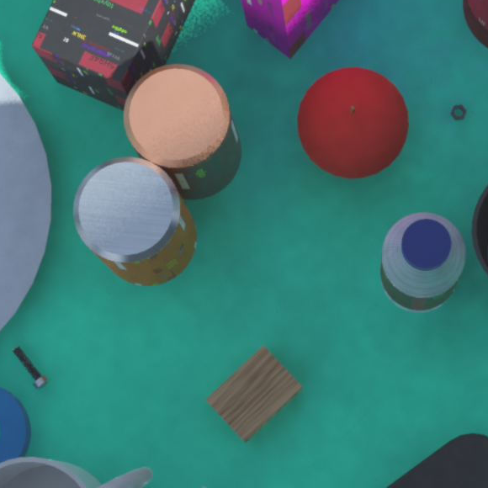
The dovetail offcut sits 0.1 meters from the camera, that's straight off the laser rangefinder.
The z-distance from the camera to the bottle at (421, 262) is 1.064 meters.
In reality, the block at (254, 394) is 0.051 meters wide.
